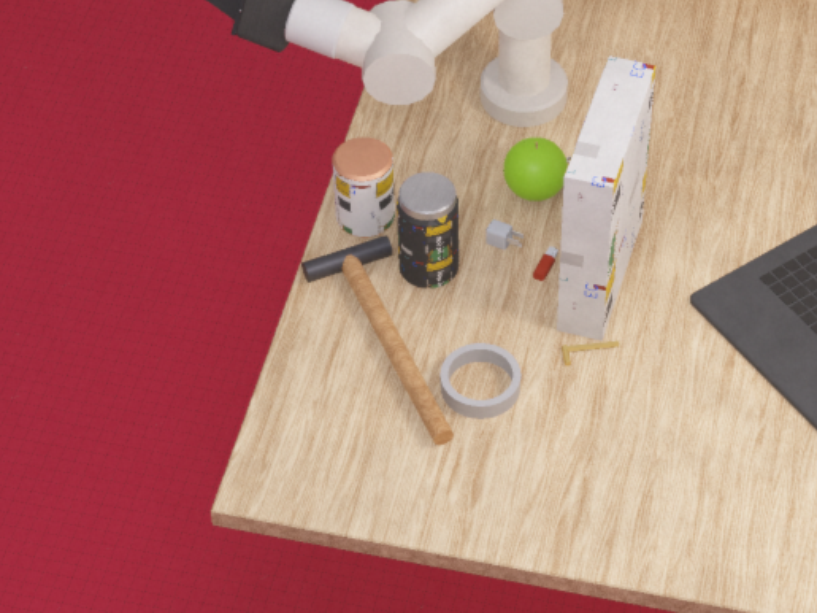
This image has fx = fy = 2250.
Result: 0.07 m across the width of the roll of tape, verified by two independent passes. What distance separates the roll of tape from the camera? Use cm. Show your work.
Real span = 7.0 cm (your figure)
Endpoints: (441, 381), (519, 381)
Apparent span = 519 - 441 = 78 px
Depth = focal length × real span / apparent span = 2250 × 7.0 / 78 = 201.9 cm
